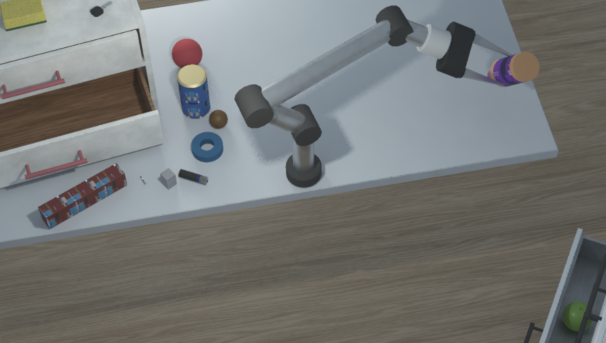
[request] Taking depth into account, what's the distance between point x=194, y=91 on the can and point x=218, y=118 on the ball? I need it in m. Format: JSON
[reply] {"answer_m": 0.09}
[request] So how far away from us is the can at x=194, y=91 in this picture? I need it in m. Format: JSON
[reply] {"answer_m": 2.87}
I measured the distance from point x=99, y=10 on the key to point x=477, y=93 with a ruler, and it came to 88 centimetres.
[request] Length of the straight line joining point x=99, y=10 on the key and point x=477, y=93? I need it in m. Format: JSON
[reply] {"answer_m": 0.88}
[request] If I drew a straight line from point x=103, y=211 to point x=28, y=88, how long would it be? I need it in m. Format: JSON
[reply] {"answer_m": 0.31}
